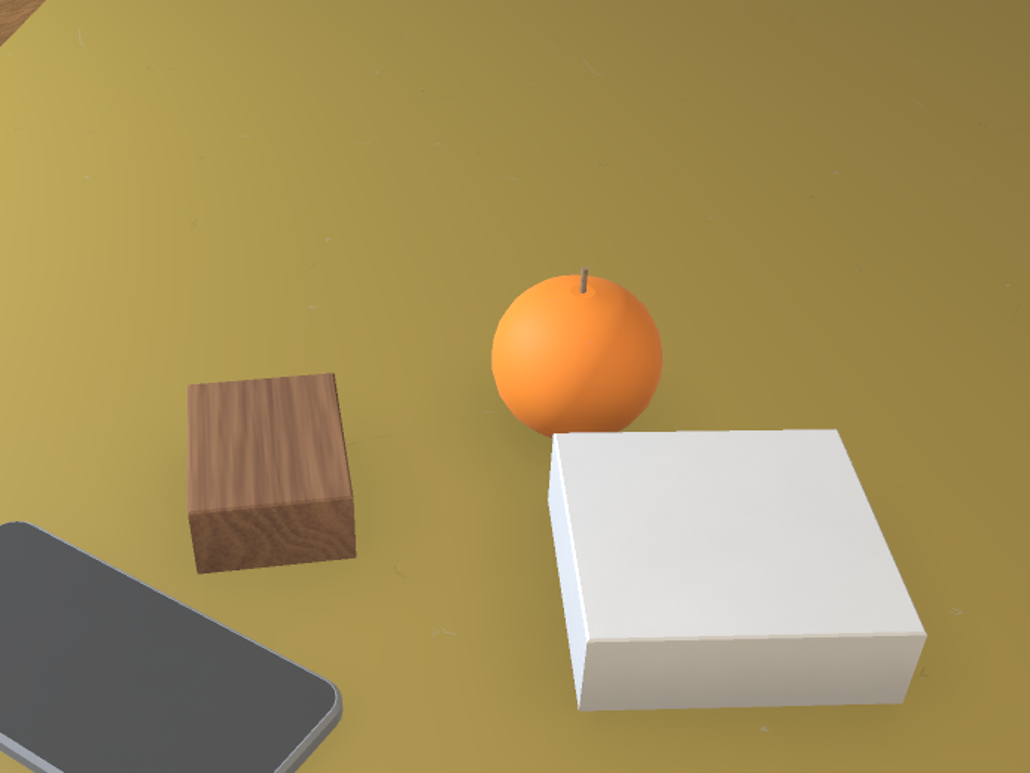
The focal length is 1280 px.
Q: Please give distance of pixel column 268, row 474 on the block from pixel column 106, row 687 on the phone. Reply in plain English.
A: Roughly 0.093 m in a straight line.
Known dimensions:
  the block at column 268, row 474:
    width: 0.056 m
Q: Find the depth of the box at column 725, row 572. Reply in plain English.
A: Depth: 0.41 m.
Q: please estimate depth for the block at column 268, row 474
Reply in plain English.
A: Depth: 0.45 m.
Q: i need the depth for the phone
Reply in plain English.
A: The depth is 0.402 m.
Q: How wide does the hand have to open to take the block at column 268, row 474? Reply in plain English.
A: You said it's 0.056 m.
